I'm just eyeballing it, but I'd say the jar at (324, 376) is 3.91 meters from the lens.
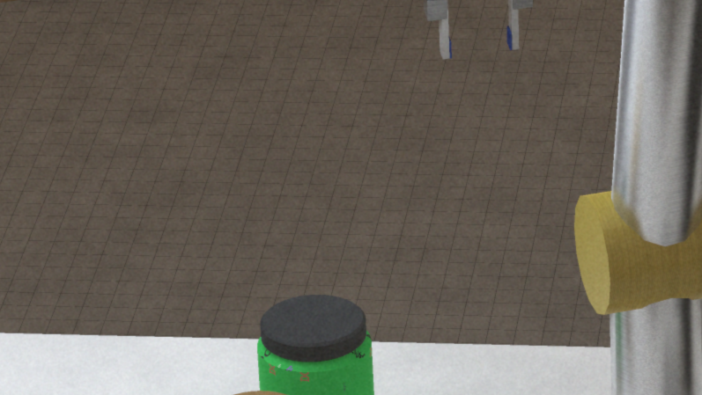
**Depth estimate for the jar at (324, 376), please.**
roughly 3.16 meters

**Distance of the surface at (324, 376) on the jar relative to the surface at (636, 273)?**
roughly 0.25 meters

